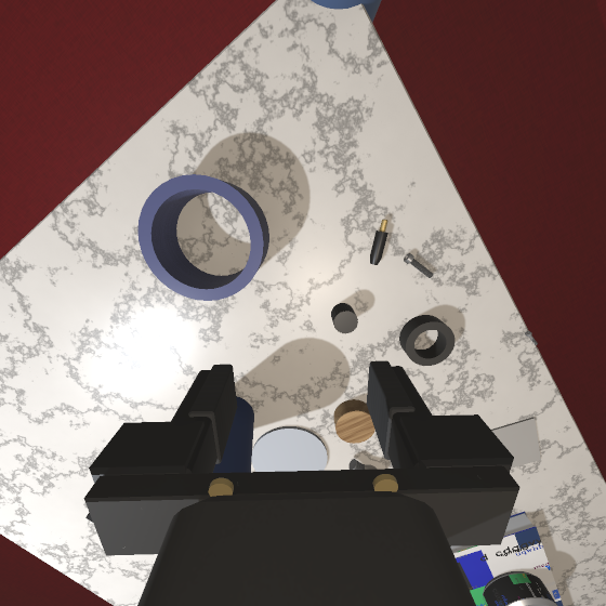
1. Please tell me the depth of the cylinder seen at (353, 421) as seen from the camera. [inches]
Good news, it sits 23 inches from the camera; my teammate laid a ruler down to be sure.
The depth is 23 inches.
